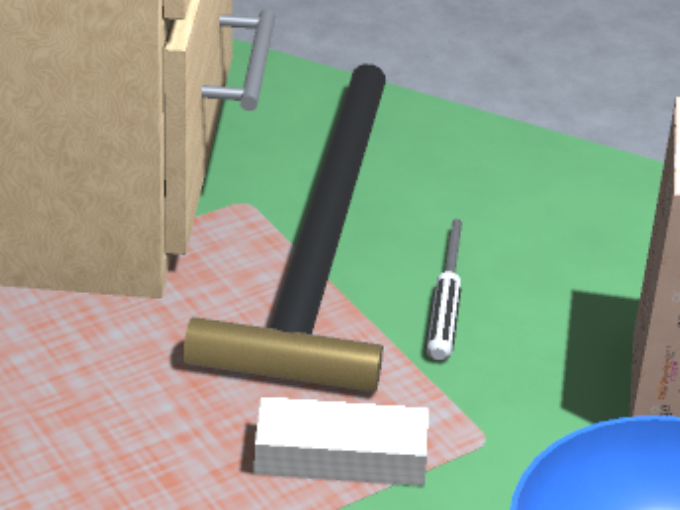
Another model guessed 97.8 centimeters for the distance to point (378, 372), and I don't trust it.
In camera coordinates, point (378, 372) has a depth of 101.2 centimeters.
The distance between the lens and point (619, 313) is 108.6 centimeters.
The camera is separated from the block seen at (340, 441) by 94.9 centimeters.
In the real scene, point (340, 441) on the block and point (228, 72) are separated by 38.6 centimeters, point to point.
